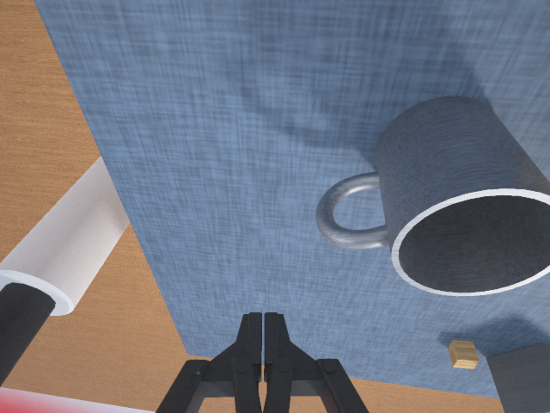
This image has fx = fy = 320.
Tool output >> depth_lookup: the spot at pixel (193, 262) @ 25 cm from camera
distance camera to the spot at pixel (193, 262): 25 cm.
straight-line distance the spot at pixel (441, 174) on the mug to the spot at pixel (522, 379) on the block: 26 cm.
